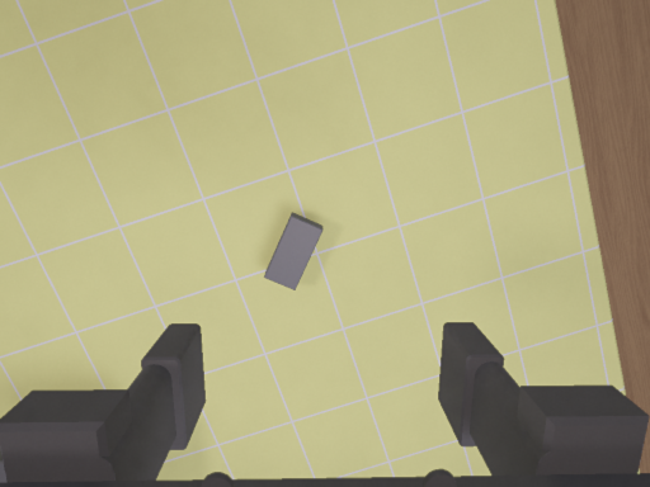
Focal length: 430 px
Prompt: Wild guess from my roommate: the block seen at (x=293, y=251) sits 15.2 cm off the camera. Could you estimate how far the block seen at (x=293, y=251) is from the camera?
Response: 23.2 cm.

